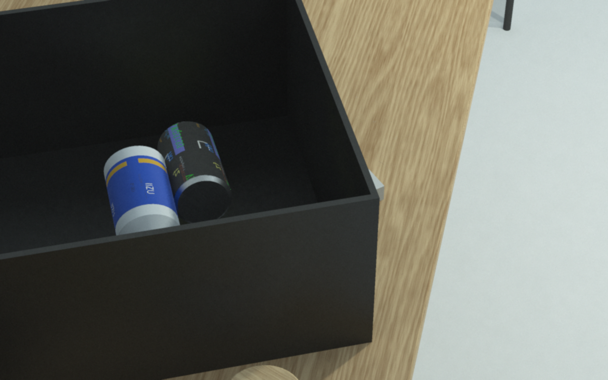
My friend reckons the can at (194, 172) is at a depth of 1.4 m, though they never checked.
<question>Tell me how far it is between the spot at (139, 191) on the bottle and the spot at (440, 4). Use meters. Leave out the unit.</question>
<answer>0.7</answer>
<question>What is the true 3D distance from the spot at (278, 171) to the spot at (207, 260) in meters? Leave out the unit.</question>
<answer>0.4</answer>
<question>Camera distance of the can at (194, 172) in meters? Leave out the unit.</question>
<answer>1.6</answer>
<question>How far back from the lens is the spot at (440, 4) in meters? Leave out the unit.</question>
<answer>2</answer>
